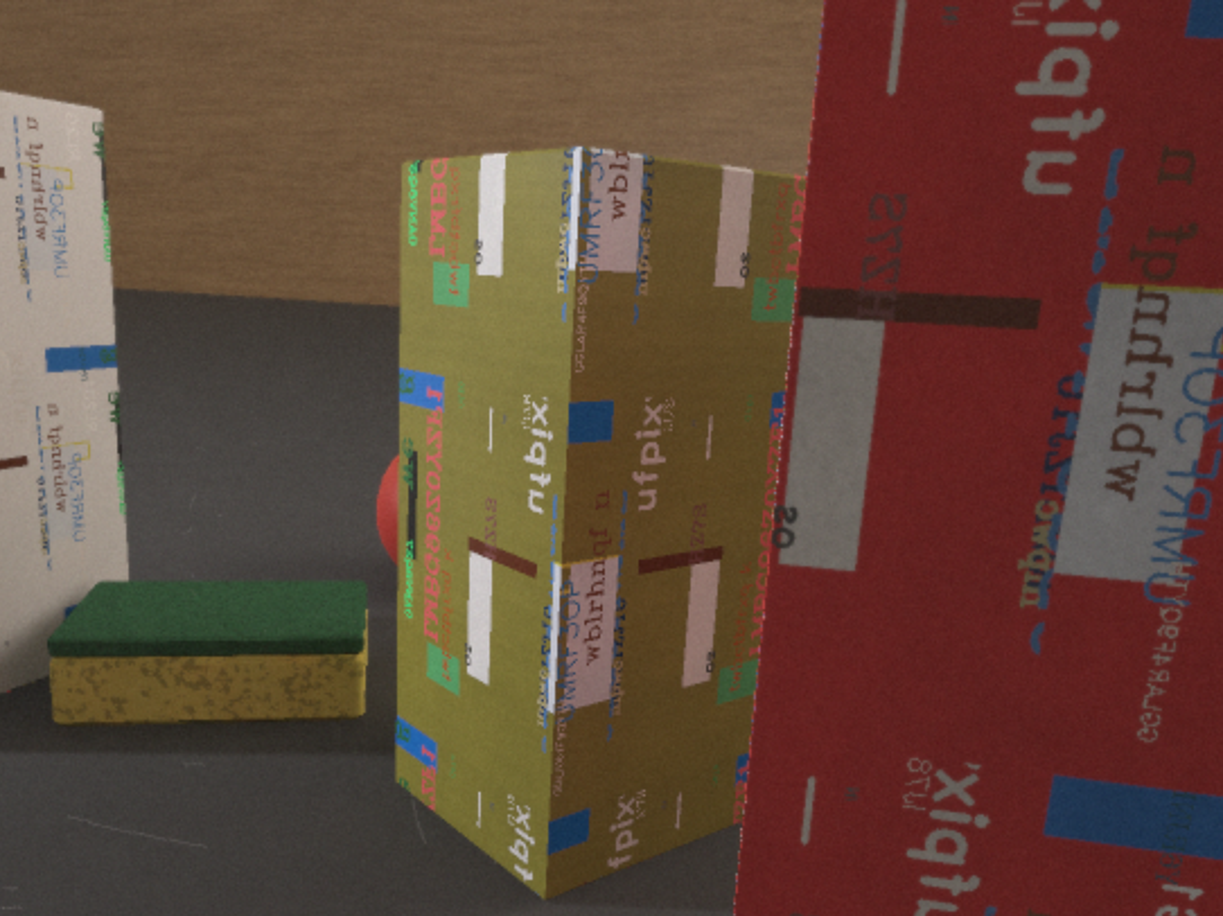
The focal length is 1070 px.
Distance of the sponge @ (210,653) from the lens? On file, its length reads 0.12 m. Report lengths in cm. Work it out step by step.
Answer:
Real size ≈ 12.0 cm (from the question)
Edge pixels: (48, 653), (364, 653)
Size in the image = 364 - 48 = 316 px
Depth = focal length · real size / size in the image = 1070 · 12.0 / 316 = 40.6 cm
